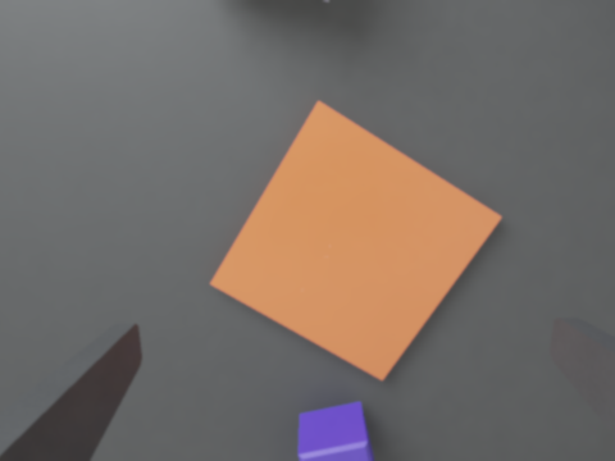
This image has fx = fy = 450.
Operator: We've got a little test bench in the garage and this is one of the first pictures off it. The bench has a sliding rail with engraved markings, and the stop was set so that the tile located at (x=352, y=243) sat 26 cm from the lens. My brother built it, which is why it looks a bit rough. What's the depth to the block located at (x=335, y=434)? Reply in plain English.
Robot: Measured from the camera, the block located at (x=335, y=434) is 26.5 cm away.
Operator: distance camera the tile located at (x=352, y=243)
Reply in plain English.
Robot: The tile located at (x=352, y=243) has a depth from the camera of 26 cm.
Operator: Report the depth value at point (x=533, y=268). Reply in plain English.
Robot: The distance from the camera to point (x=533, y=268) is 26.9 cm.
